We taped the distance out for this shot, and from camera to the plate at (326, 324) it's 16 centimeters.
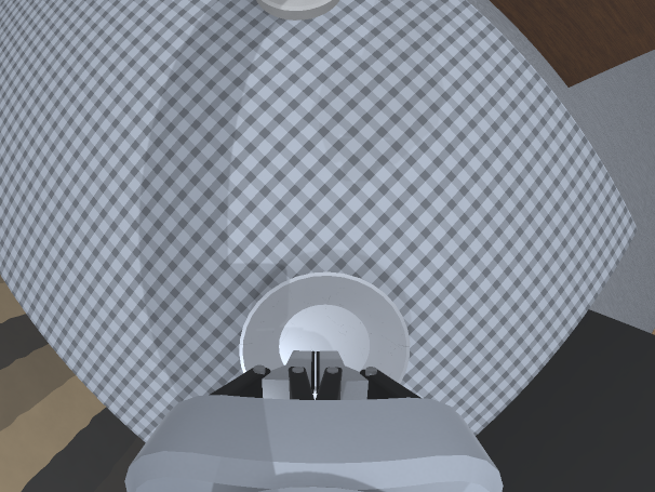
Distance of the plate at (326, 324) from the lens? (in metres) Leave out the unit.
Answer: 0.16
